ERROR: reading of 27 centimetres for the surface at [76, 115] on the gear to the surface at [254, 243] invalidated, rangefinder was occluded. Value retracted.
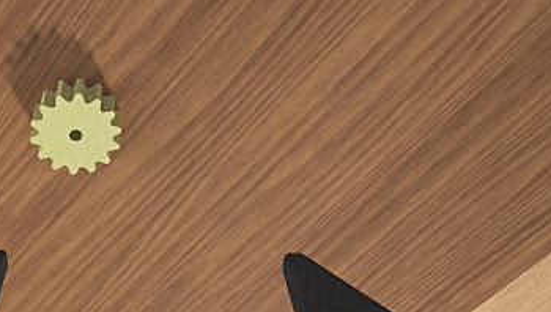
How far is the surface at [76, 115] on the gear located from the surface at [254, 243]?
Approx. 16.7 centimetres.
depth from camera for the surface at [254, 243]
Approx. 41 centimetres.
